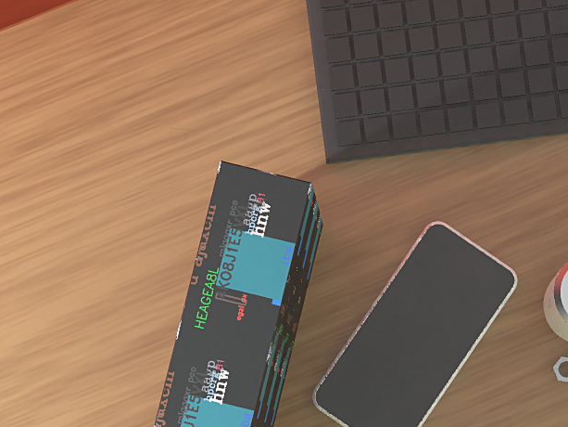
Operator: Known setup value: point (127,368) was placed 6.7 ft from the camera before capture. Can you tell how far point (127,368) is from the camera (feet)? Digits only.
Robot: 6.7
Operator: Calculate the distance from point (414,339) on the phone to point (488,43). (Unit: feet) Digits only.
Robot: 0.7
